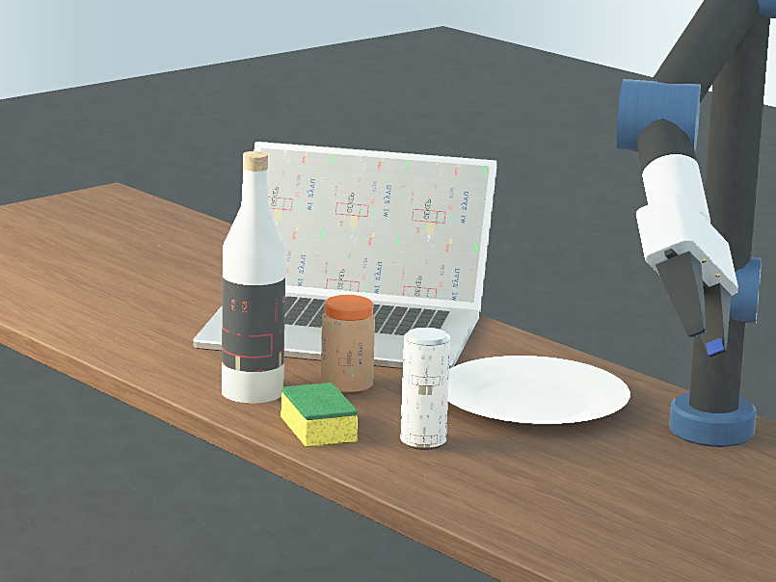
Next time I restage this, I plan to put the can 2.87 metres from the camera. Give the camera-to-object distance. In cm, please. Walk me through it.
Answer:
True span ≈ 14.1 cm
Edges: (423, 449), (427, 328)
Apparent span = sqrt((427 - 423)^2 + (449 - 328)^2) = 121 px
Focal length ≈ 2360 px
Depth = focal length * true span / apparent span = 2360 * 14.1 / 121 = 275.0 cm
